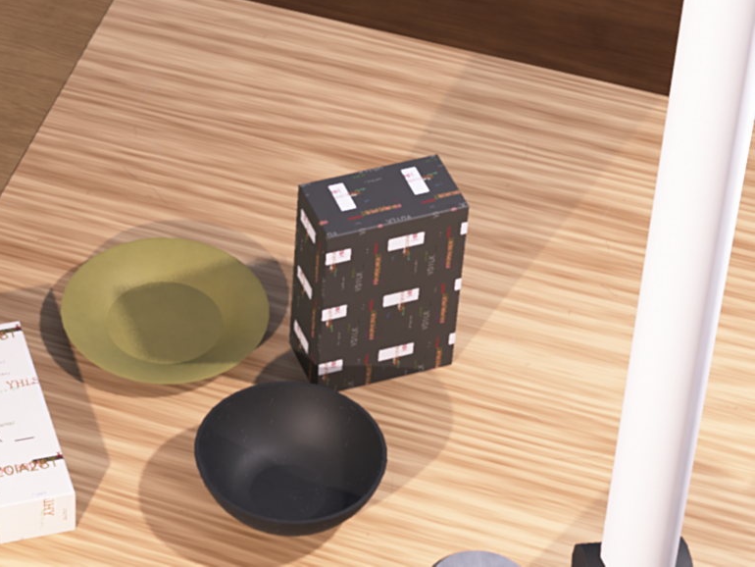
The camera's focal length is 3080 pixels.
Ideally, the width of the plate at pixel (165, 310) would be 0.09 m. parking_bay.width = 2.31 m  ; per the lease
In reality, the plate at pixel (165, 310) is 0.15 m wide.
